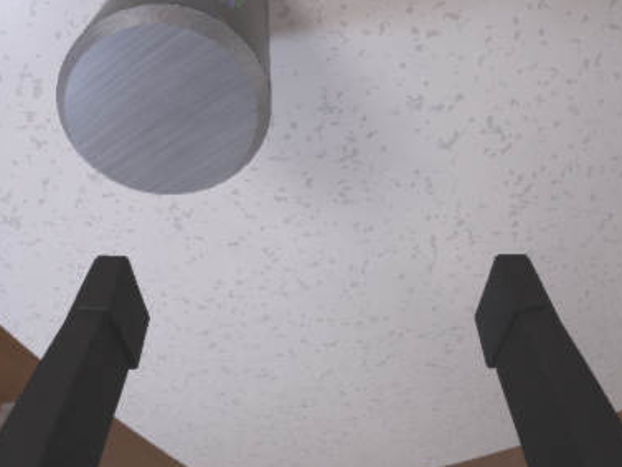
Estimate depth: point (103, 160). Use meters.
About 0.151 meters.
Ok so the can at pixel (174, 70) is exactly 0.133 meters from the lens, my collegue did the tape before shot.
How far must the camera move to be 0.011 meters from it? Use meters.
That comes to 0.122 meters.
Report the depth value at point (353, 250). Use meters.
0.366 meters from the camera.
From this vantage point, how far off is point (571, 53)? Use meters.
0.265 meters from the camera.
